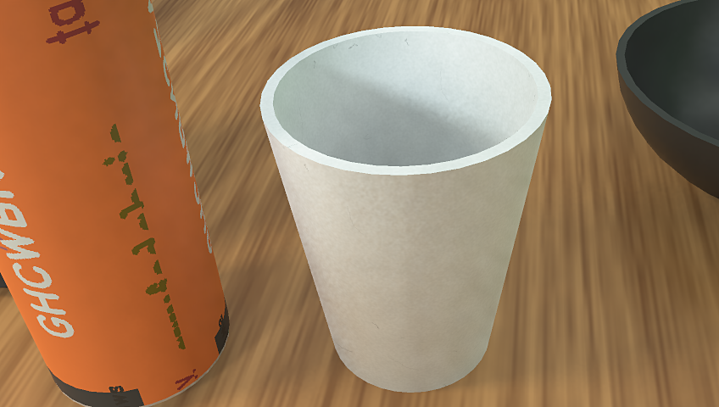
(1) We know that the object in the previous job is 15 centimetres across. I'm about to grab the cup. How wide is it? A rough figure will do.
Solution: 6 centimetres
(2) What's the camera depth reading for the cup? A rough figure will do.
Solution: 16 centimetres
